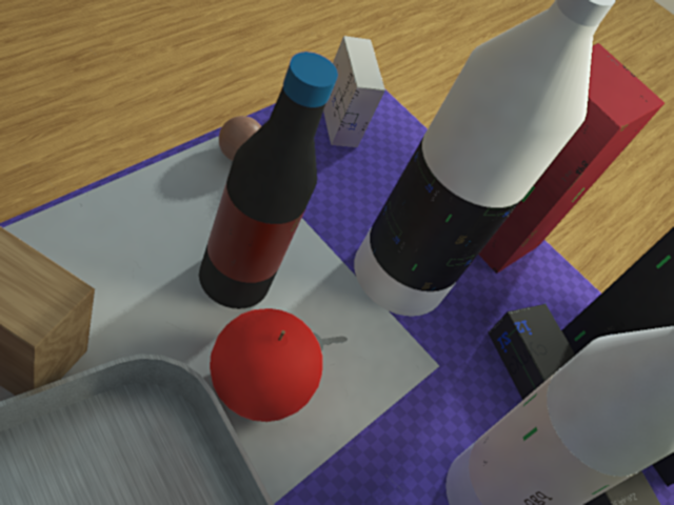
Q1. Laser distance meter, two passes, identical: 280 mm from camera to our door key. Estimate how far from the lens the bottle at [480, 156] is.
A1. 519 mm.

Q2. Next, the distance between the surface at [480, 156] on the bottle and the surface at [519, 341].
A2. 201 mm.

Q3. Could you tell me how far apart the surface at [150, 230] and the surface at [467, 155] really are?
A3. 273 mm.

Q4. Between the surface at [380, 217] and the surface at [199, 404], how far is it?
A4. 211 mm.

